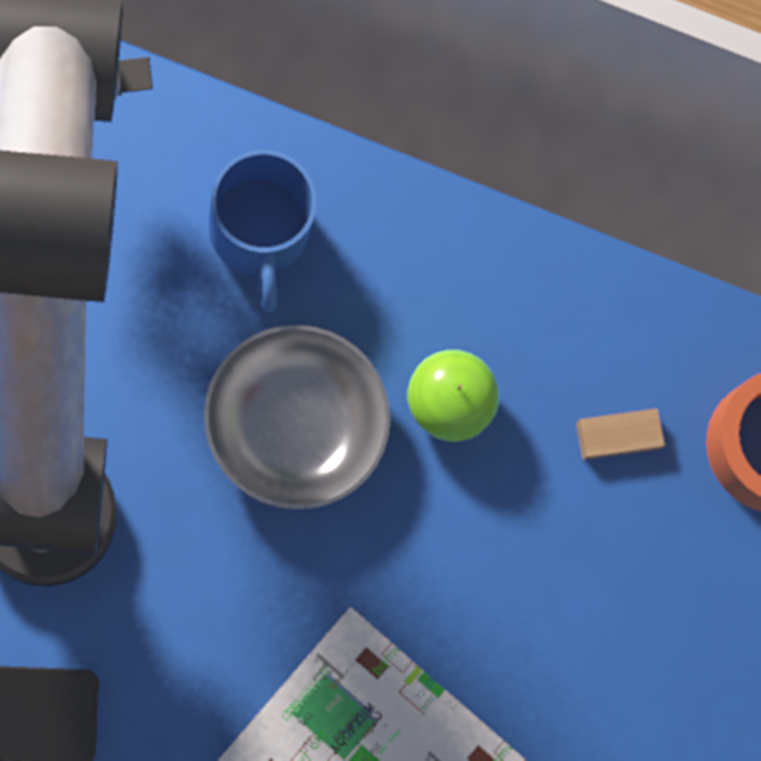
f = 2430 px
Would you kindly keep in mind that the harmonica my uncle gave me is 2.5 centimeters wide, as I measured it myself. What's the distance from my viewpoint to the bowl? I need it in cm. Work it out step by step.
Actual span ≈ 13.5 cm
Opposite edges: (204, 417), (389, 417)
Span in pixels = 389 - 204 = 185 px
Depth = focal length · actual span / span in pixels = 2430 · 13.5 / 185 = 177.3 cm
